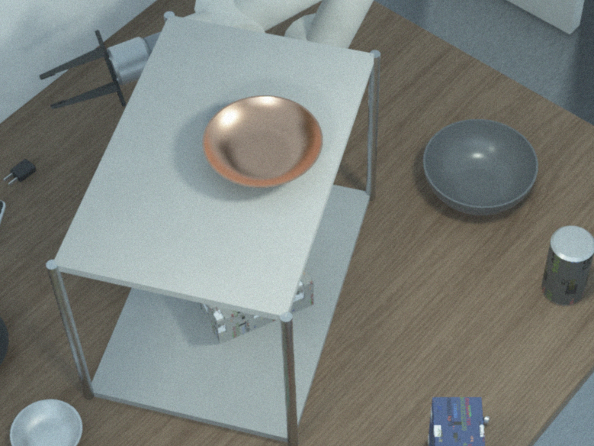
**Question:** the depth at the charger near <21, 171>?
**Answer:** 2.28 meters

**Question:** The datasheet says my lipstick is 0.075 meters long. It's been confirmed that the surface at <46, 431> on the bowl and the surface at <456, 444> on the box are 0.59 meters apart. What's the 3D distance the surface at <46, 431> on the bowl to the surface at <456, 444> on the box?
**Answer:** 0.59 meters

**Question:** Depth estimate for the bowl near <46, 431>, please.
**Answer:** 2 meters

